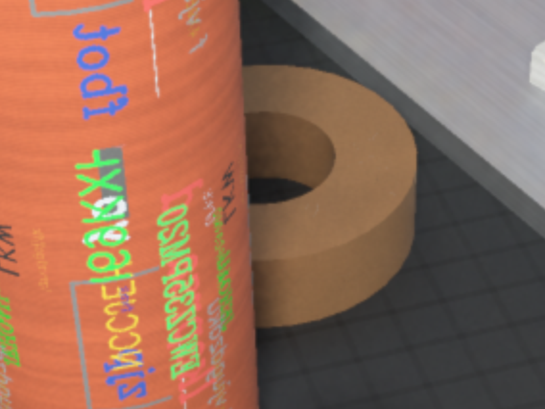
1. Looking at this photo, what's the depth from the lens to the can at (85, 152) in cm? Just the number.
27.1
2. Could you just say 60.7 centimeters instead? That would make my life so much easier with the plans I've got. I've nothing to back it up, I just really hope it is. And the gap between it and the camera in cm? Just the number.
27.1
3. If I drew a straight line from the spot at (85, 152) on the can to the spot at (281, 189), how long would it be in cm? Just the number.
14.7
